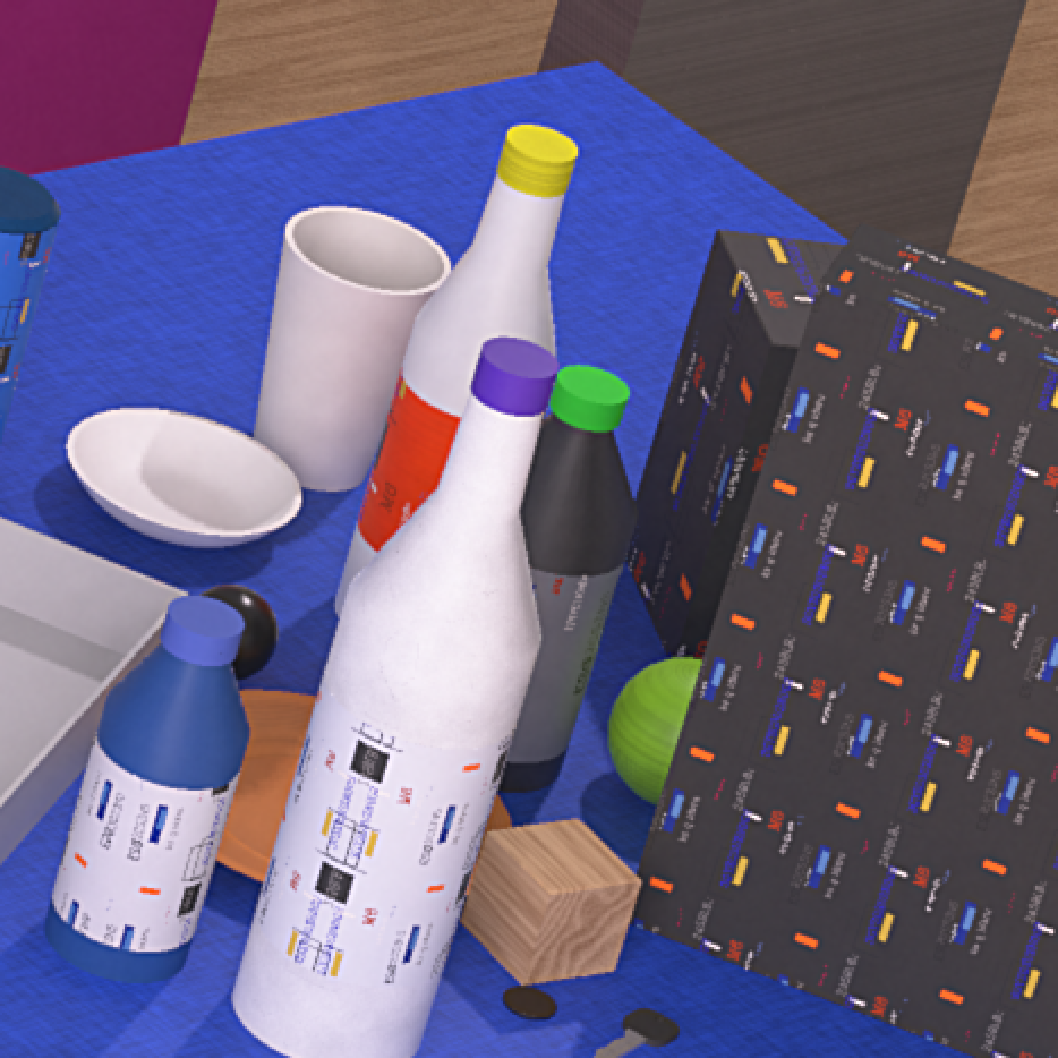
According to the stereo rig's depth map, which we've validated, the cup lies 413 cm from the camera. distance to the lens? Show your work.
Depth = 413.0 cm, as given
Answer: 413.0 cm
